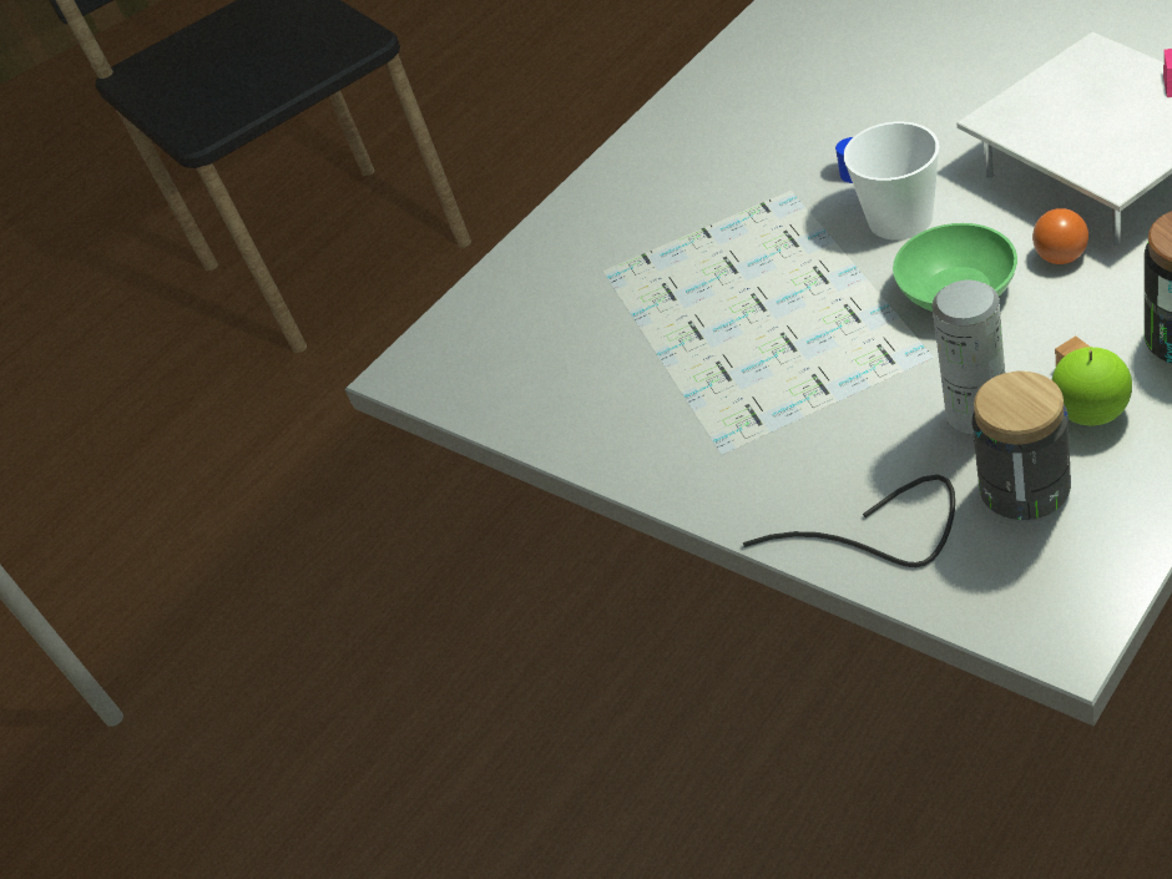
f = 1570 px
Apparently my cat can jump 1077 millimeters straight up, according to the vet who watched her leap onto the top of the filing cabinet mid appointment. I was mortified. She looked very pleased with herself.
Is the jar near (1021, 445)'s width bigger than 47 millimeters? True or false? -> true
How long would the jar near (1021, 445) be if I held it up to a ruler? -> 117 millimeters
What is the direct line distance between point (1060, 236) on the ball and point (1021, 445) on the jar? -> 304 millimeters
